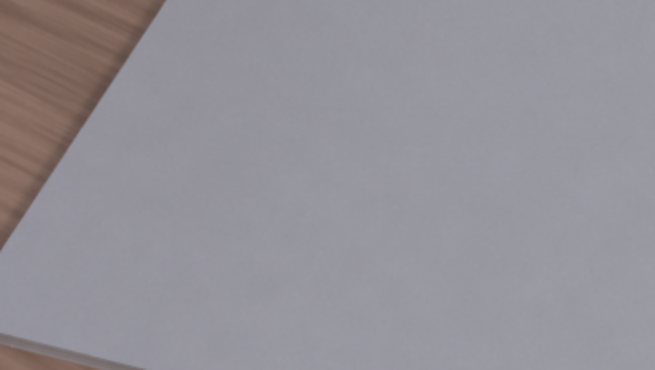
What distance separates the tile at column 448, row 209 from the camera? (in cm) 51.5
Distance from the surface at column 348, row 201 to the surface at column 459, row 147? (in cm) 2
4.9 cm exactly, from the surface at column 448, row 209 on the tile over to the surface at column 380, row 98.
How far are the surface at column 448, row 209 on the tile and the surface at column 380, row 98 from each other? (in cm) 4.9
